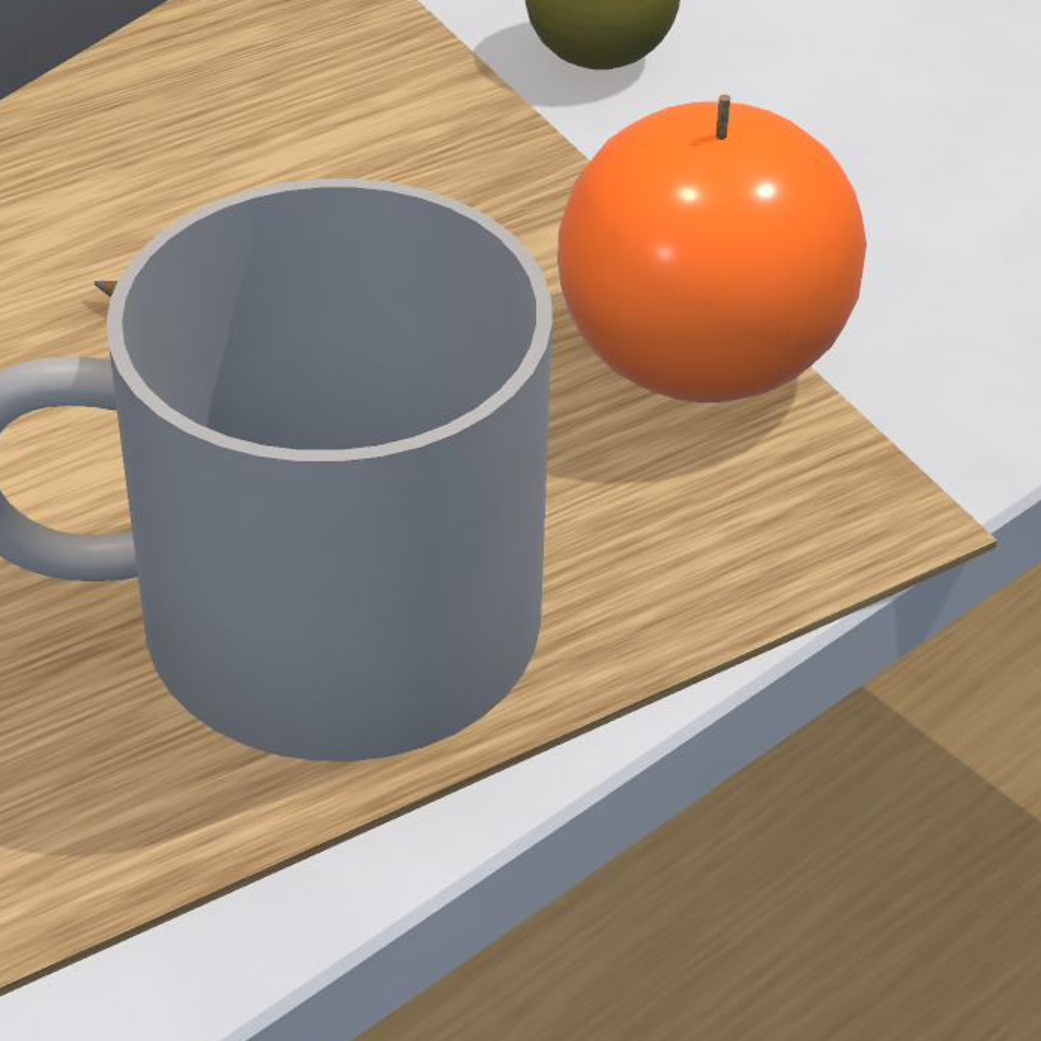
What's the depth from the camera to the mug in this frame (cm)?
46.1 centimeters
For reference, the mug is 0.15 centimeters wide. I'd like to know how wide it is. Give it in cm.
It looks closer to 11.3 centimeters, so I'd double-check that 0.15 centimeters.
